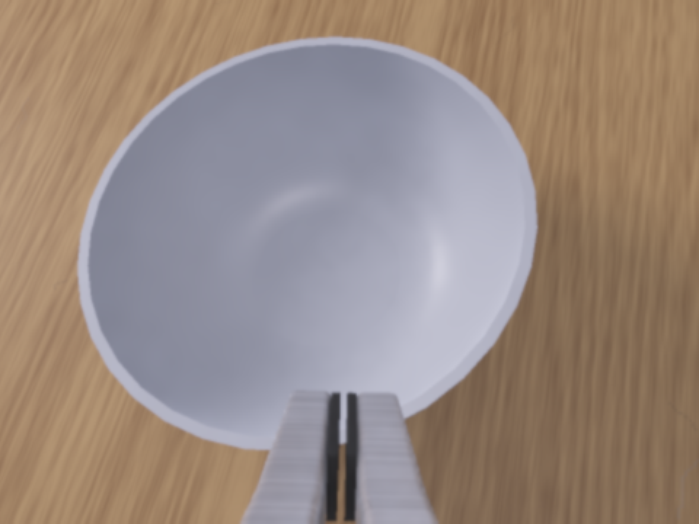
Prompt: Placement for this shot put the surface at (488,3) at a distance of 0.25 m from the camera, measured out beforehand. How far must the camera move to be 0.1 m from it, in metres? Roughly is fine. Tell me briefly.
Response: That would be 0.15 m.

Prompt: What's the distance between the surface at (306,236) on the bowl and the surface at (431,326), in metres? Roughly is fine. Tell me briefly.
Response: I get 0.05 m.

